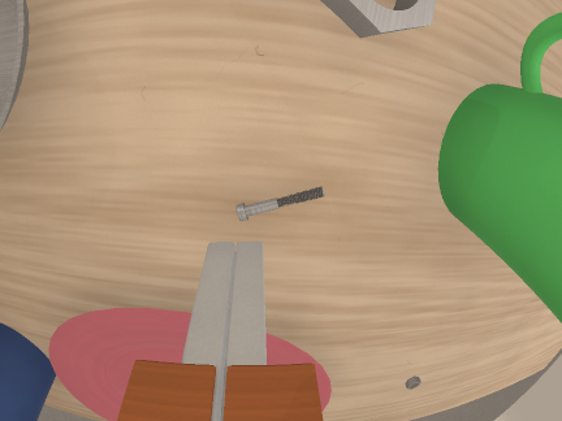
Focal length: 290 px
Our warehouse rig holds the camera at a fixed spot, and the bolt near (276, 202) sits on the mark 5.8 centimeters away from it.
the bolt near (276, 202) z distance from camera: 5.8 centimeters
